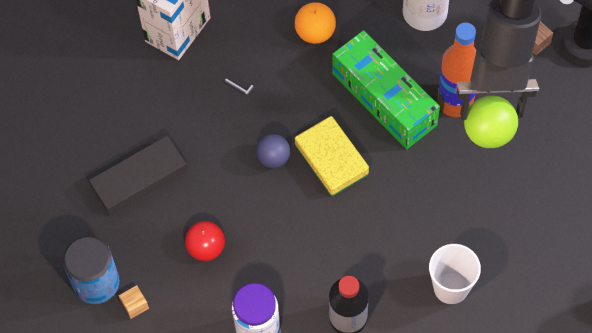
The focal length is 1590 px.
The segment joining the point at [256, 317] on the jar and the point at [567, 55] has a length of 0.72 m.
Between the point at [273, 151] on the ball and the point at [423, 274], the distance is 0.31 m.
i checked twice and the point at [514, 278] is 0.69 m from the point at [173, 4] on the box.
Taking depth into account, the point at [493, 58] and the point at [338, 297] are 0.45 m apart.
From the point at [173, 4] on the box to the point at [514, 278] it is 0.69 m.
